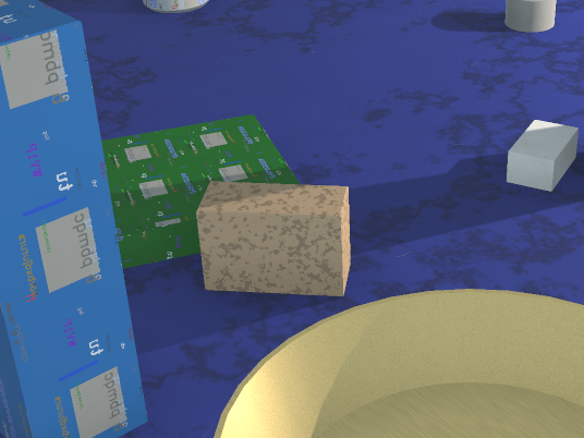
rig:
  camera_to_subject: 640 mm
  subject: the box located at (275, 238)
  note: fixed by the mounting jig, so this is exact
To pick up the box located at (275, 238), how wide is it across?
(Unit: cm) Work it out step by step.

Depth = 64.0 cm (from the question)
Opposite edges: (200, 236), (349, 241)
Span in pixels = √((349 - 200)² + (241 - 236)²) = 149 px
Focal length ≈ 1090 px
Real span = depth × span in pixels / focal length = 64.0 × 149 / 1090 = 8.7 cm
